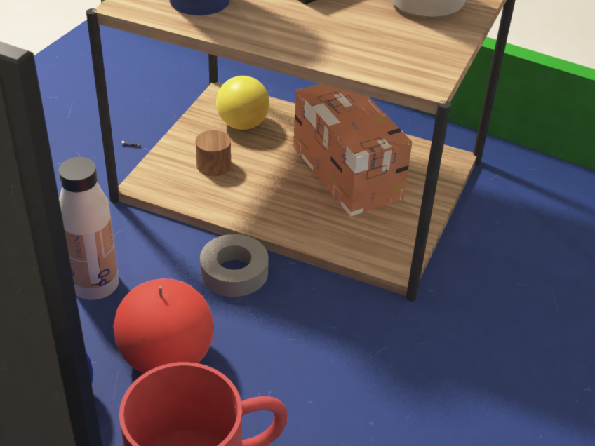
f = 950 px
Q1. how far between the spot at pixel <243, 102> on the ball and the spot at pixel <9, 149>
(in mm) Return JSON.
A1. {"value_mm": 661}

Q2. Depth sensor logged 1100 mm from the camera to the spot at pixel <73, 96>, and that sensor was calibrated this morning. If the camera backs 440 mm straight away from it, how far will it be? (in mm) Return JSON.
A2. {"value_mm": 1540}

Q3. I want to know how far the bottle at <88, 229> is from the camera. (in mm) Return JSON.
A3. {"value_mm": 807}

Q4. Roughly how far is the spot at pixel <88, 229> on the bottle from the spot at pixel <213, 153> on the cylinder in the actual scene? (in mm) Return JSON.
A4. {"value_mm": 198}

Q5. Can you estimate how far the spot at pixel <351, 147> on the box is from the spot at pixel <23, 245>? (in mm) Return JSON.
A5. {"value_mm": 564}

